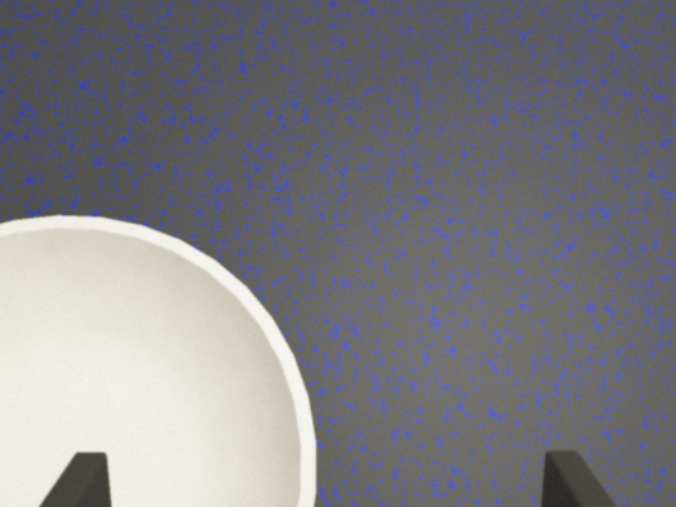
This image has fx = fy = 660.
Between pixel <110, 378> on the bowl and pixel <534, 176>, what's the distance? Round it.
around 14 cm
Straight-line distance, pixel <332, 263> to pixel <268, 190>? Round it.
around 3 cm
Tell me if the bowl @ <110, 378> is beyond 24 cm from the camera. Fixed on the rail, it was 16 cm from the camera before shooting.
no
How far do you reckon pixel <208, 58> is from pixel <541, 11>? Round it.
around 12 cm
